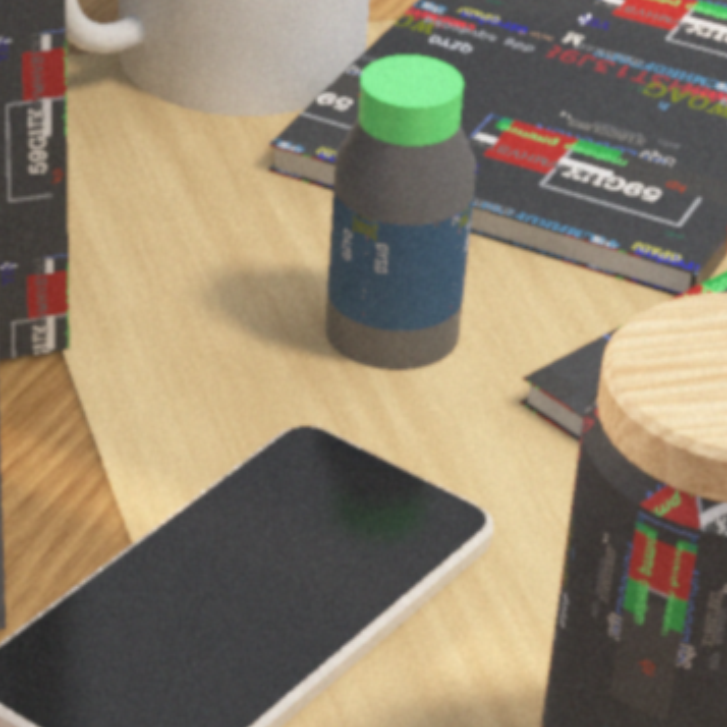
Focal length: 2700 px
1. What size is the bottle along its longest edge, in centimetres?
9.7 cm.
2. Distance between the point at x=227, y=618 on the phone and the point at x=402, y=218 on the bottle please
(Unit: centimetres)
14.4 cm.
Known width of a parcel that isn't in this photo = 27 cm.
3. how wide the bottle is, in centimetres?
4.2 cm.
